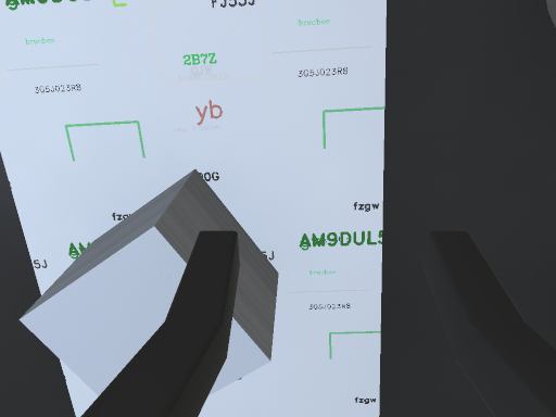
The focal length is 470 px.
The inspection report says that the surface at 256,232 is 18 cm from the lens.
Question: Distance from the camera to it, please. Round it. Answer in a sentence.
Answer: It's 18 cm away.

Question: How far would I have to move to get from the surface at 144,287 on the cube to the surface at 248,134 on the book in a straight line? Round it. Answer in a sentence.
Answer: I get 7 cm.

